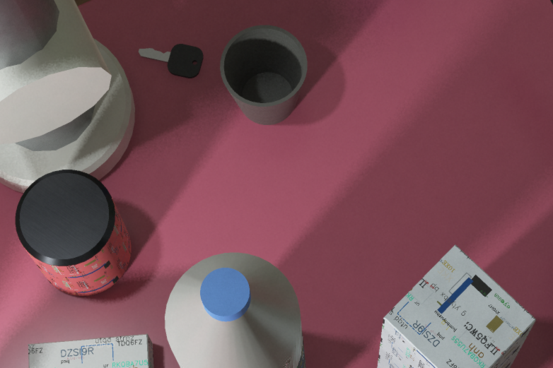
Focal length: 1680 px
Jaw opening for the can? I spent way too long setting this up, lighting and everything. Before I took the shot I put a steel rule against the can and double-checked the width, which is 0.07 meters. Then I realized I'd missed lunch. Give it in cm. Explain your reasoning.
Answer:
Actual size: about 7.0 cm (from the question)
Answer: 7.0 cm
